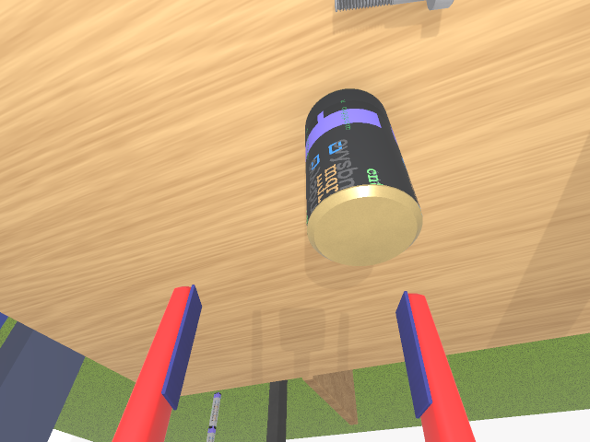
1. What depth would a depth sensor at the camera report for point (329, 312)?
Point (329, 312) sits about 49.3 centimetres away.
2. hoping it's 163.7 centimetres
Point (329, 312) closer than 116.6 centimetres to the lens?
Yep
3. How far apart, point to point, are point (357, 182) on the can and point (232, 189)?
It comes to 17.9 centimetres.
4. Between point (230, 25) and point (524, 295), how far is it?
~46.7 centimetres
